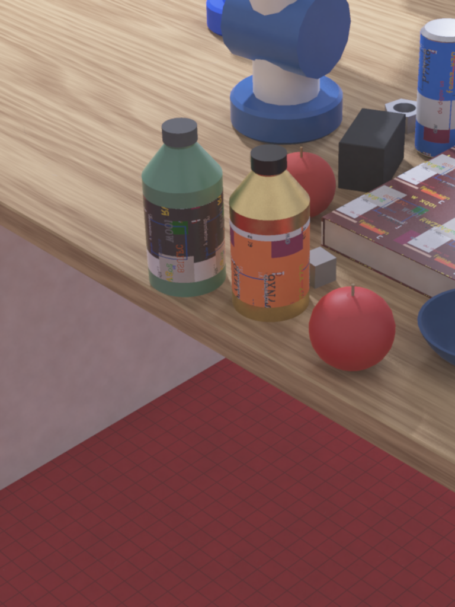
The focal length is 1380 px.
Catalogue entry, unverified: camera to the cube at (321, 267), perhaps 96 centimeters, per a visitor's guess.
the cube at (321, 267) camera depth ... 120 centimeters
